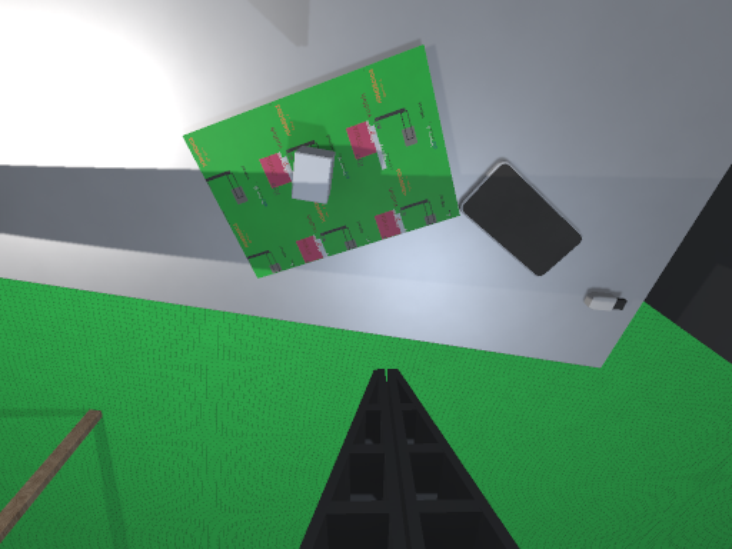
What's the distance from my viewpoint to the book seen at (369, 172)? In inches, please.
Approximately 14.1 in.
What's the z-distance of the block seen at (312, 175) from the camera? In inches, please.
Approximately 12.3 in.
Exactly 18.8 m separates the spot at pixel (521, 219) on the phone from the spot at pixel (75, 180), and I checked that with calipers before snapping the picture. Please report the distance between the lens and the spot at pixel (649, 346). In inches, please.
Approximately 51.4 in.
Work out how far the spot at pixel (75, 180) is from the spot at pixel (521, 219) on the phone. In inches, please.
18.8 m can't be right. It looks like about 18.8 in.
